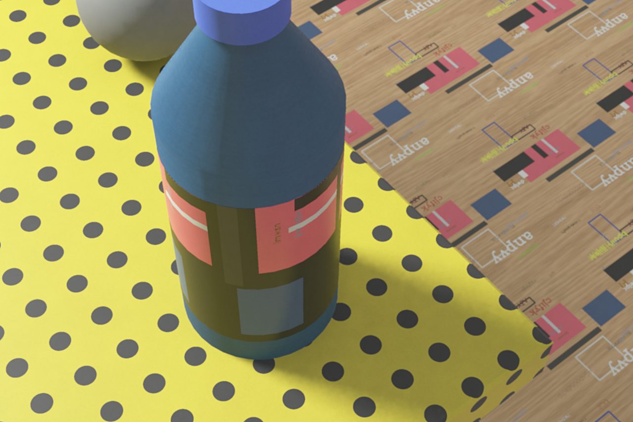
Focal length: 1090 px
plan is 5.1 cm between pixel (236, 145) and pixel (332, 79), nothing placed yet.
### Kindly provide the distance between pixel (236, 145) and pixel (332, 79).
4.2 cm

